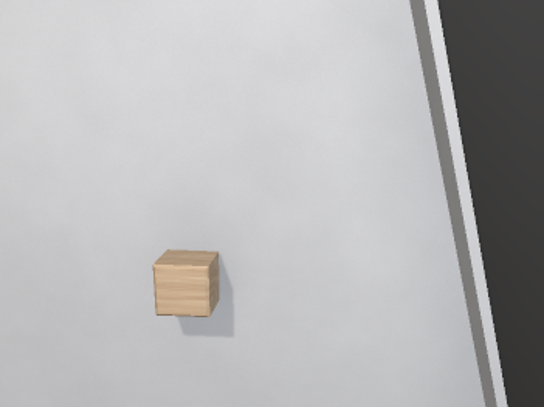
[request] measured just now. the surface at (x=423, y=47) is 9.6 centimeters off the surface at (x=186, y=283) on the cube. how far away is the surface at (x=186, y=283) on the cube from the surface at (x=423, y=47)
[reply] 9.6 centimeters
